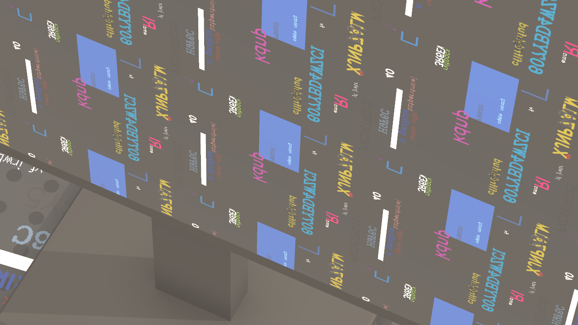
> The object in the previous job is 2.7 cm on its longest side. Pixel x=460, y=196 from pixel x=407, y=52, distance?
Looks like 11 cm.
